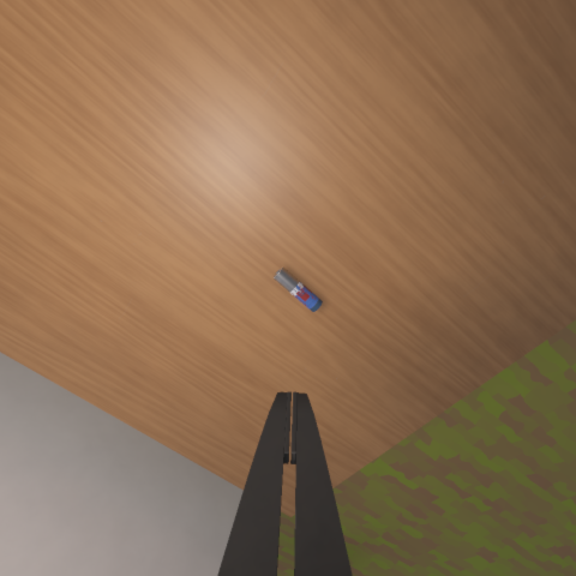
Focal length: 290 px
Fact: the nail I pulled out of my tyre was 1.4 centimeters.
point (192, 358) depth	41.4 centimeters
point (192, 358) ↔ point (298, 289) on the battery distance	19 centimeters
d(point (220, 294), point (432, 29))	33.7 centimeters
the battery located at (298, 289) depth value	34.7 centimeters
